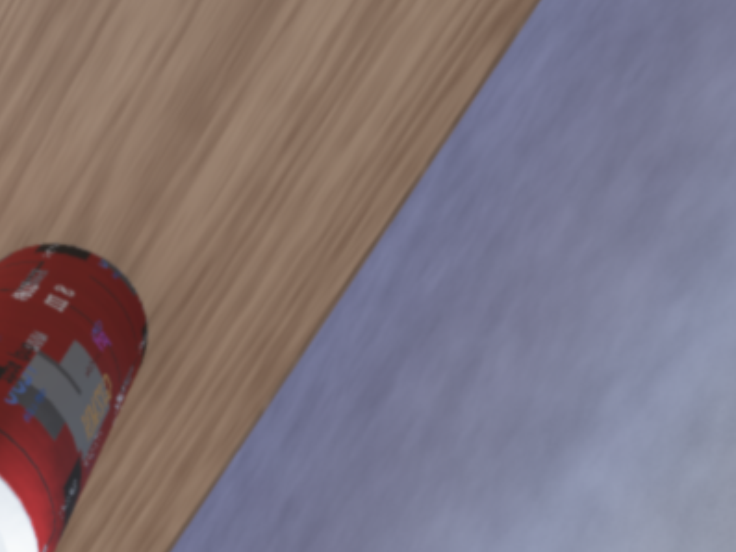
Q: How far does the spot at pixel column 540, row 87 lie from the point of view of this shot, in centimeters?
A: 77.9 centimeters
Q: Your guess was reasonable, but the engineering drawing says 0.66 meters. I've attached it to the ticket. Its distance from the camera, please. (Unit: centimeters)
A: 66 centimeters
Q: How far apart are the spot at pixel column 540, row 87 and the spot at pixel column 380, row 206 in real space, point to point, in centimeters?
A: 38 centimeters
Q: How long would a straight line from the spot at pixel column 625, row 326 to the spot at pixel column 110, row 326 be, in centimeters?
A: 17 centimeters
